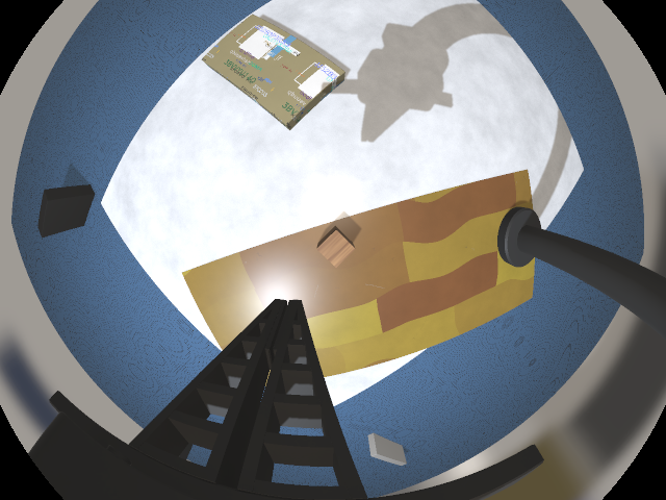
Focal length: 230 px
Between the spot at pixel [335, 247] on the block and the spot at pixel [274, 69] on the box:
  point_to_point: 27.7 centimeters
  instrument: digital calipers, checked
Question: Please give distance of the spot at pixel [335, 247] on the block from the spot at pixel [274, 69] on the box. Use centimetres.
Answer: 27.7 centimeters

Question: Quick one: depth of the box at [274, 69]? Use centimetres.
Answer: 24.8 centimeters

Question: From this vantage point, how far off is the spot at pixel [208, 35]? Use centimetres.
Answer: 112.5 centimeters

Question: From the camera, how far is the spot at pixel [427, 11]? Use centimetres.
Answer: 23.6 centimeters

